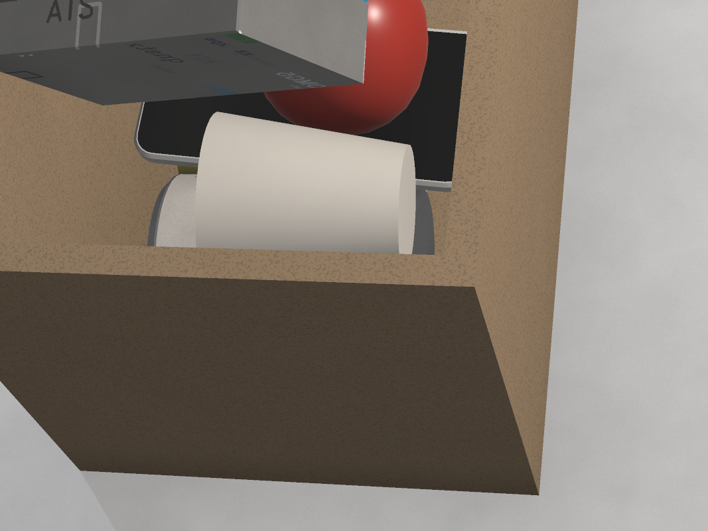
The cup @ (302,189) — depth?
32.6 in
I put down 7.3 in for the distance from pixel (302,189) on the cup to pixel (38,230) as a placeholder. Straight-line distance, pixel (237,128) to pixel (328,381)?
4.2 in
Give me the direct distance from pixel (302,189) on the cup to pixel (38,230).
4.3 in
